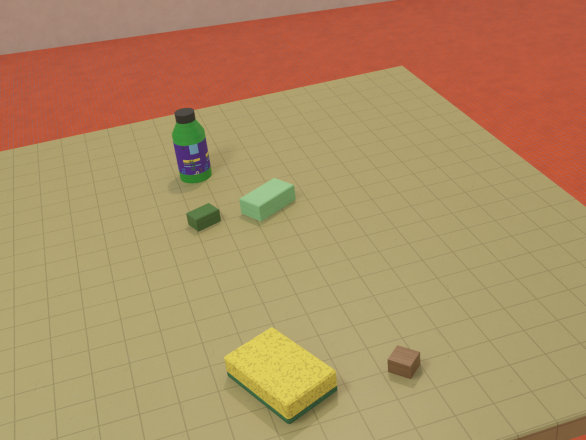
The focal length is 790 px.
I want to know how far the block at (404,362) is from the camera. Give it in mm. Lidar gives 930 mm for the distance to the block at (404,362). According to the information above, 930 mm.
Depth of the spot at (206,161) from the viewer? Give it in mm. 1397 mm from the camera.
